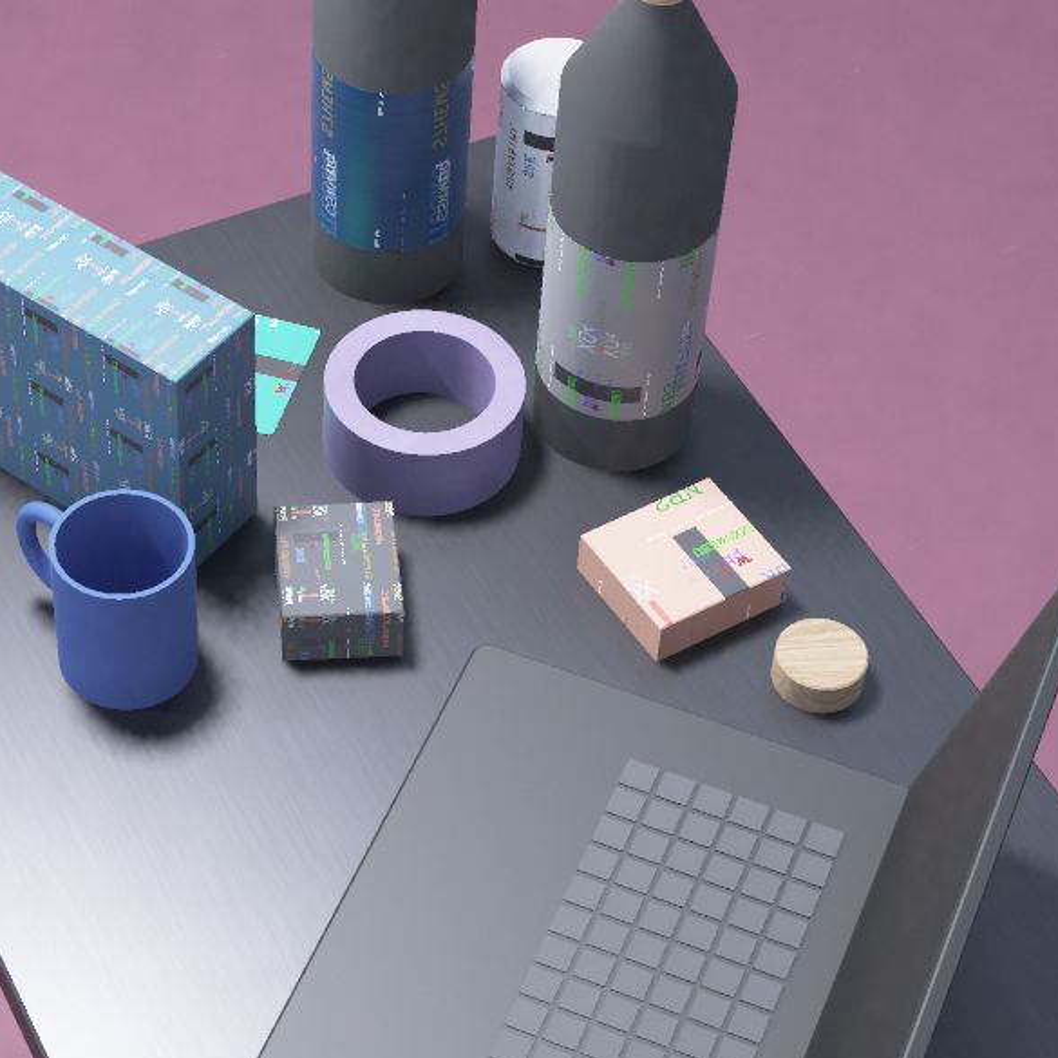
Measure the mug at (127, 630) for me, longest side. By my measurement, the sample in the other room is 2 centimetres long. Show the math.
Depth: about 153.7 cm
Endpoints: (99, 492), (131, 708)
Apparent span = sqrt((131 - 99)^2 + (708 - 492)^2) = 218 px
Focal length: about 3070 px
Actual span = depth * apparent span / focal length = 153.7 * 218 / 3070 = 10.9 cm
